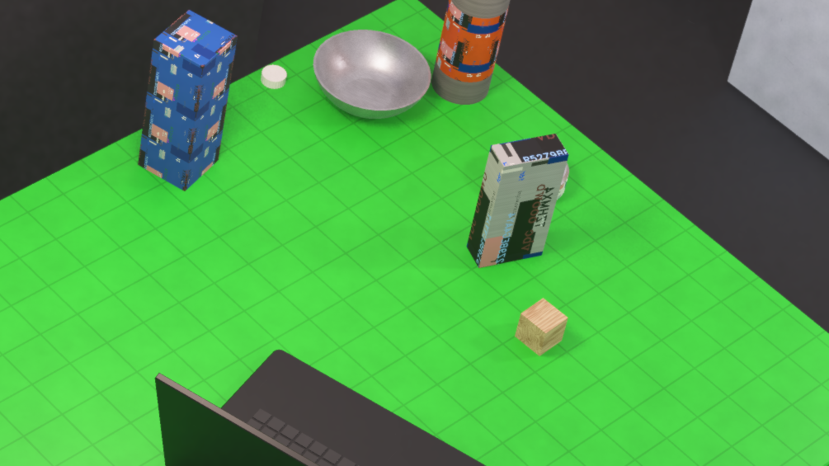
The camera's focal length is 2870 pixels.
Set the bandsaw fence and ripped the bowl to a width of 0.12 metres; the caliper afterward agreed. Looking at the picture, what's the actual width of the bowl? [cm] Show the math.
True size = 12.0 cm, as given
There's nothing to calculate: the width is 12.0 cm.
